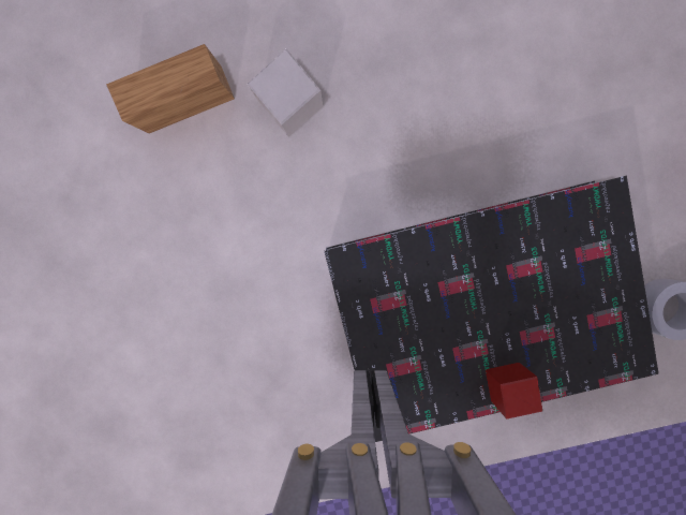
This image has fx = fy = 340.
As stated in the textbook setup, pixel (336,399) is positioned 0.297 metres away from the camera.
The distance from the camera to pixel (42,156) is 0.274 metres.
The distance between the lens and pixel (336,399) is 0.297 metres.
